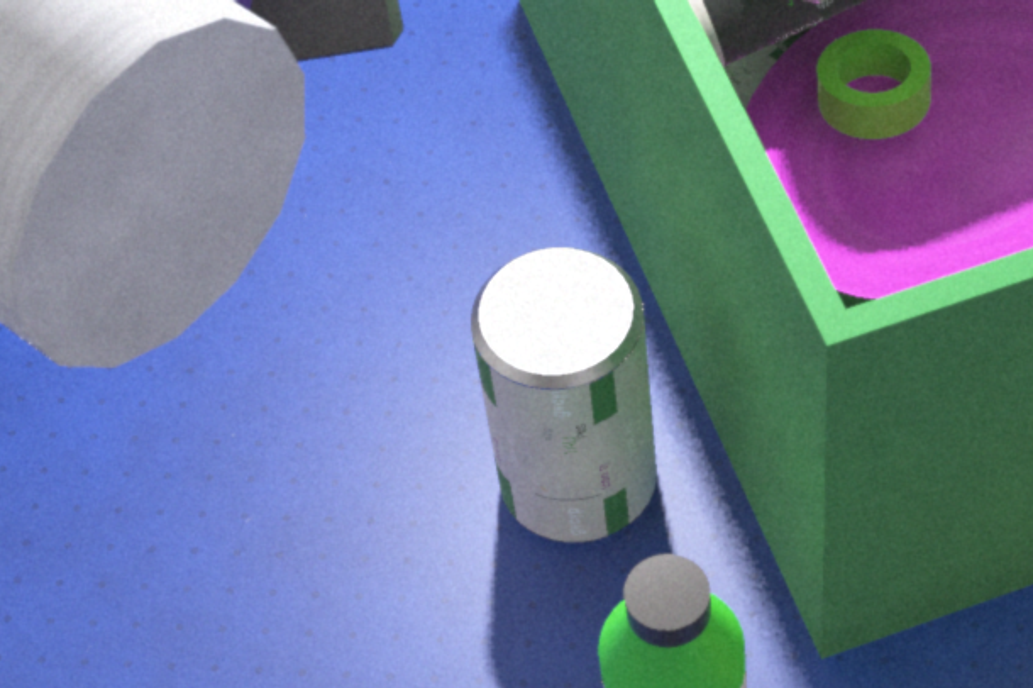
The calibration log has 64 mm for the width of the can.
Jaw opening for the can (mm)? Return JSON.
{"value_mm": 64}
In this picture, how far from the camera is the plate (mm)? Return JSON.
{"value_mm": 1095}
